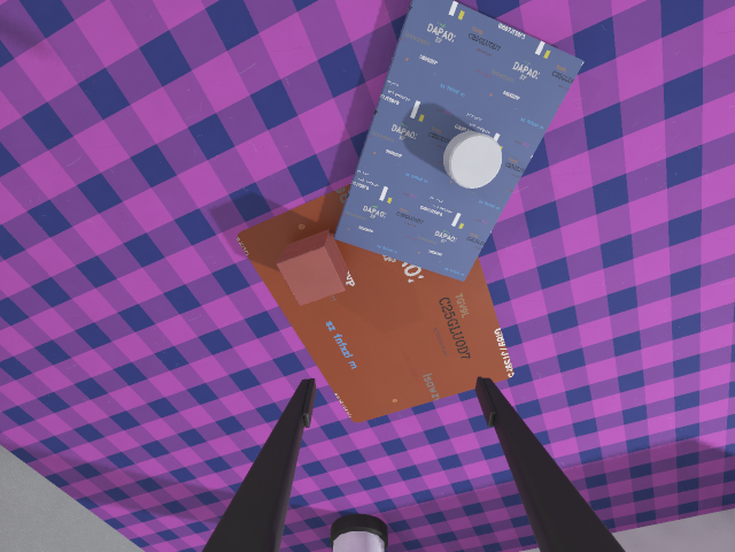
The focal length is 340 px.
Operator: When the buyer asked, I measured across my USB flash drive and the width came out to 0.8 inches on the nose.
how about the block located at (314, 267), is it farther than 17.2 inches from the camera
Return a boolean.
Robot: false
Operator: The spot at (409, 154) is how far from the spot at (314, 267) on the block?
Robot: 4.7 inches
